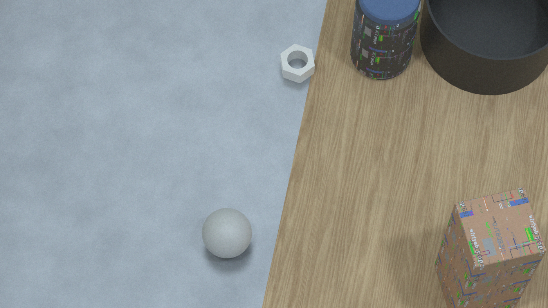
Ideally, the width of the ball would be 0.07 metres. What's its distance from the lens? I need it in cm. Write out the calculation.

Physical size: about 5.6 cm
Edges: (201, 233), (251, 233)
Size in pixels = 251 - 201 = 50 px
Focal length: about 1320 px
Depth = focal length * physical size / size in pixels = 1320 * 5.6 / 50 = 147.8 cm
